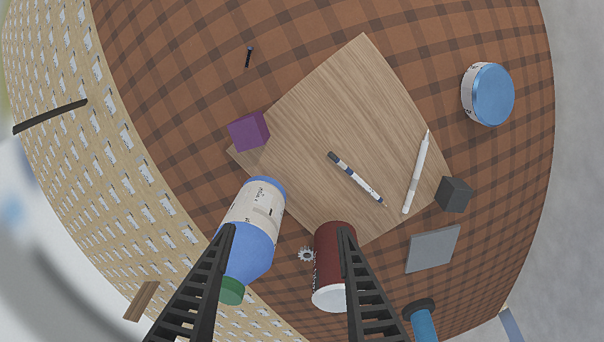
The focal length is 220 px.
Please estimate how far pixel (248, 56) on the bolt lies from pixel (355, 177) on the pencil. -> About 20.1 centimetres apart.
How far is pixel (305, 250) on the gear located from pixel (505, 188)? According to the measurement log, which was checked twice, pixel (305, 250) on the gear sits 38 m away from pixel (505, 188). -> Roughly 38.2 centimetres. The 38 m figure must have the wrong number or unit.
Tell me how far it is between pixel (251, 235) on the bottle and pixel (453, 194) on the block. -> 25.7 centimetres or so.
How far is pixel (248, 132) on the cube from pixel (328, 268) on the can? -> Close to 18 centimetres.
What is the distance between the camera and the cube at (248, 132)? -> About 23.6 centimetres.
